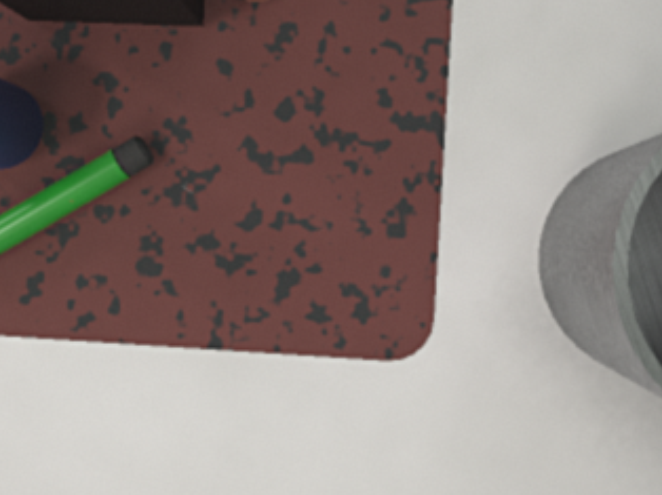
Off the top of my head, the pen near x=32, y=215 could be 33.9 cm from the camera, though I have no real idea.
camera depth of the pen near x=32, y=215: 25.4 cm
